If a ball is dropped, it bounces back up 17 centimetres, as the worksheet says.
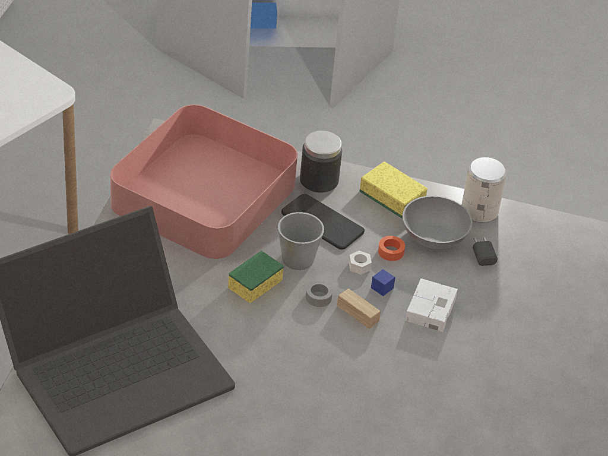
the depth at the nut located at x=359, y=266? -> 287 centimetres
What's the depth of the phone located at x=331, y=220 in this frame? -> 298 centimetres
